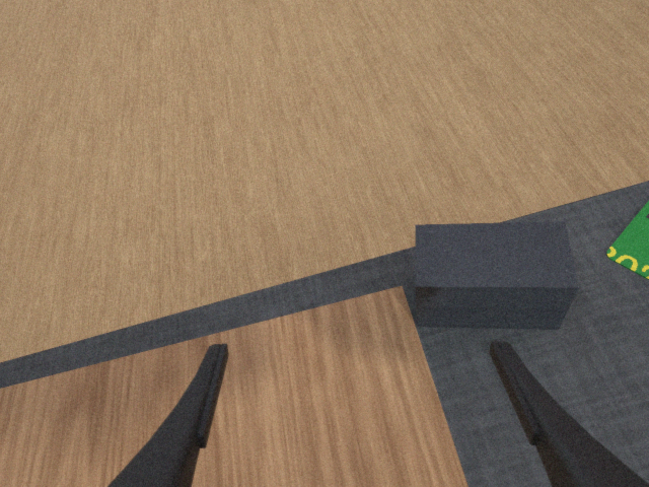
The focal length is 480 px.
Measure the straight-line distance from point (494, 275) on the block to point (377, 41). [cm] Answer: Roughly 148 centimeters
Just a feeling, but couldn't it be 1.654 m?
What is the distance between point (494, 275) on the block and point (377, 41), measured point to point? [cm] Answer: Roughly 148 centimeters
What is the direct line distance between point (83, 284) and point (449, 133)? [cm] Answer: Roughly 97.5 centimeters
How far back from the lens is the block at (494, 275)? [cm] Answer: Roughly 17.3 centimeters
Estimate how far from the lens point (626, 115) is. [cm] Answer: Roughly 114.3 centimeters
